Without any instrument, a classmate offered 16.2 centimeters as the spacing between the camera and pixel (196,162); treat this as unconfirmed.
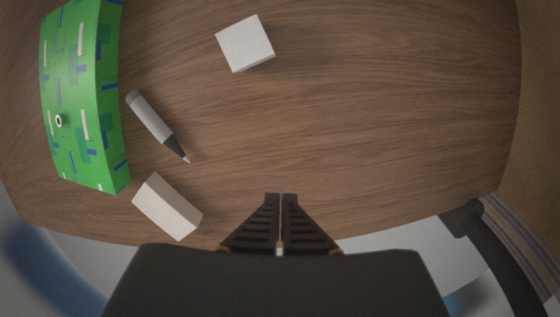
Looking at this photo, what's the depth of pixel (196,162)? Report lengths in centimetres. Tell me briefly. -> Pixel (196,162) sits about 22.3 centimeters away.
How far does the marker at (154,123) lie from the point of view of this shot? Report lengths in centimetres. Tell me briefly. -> Depth: 18.5 centimeters.
